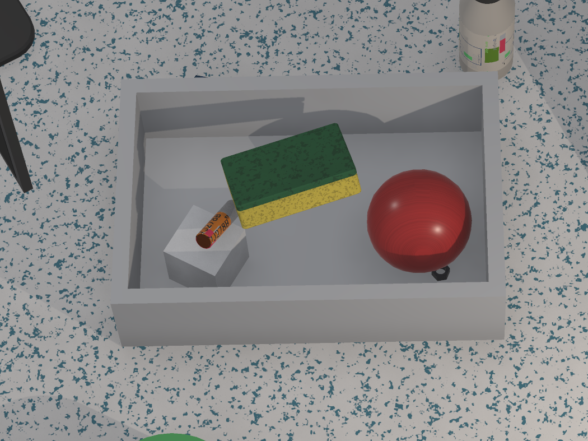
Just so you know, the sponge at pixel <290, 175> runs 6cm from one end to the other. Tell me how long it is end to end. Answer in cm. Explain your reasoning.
True size = 6.0 cm (your figure)
So the length is 6.0 cm.
